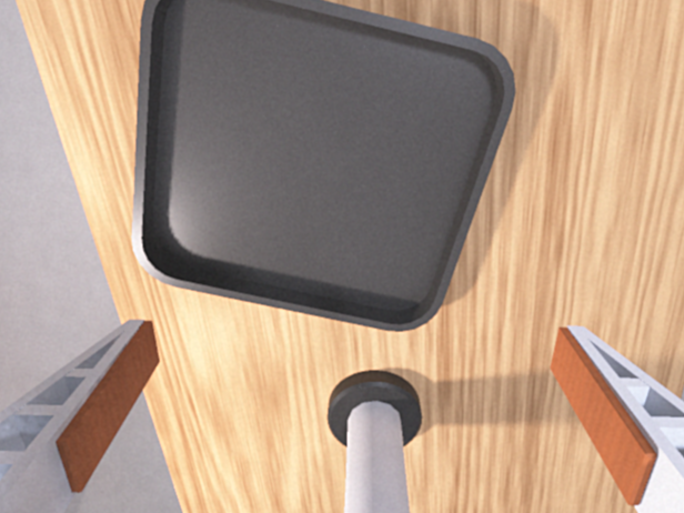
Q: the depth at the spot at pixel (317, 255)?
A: 405 millimetres
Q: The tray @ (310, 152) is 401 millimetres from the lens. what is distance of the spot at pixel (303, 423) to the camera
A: 531 millimetres
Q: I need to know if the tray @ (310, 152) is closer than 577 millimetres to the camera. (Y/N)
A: Y
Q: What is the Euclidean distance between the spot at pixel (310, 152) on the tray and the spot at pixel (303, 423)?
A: 298 millimetres
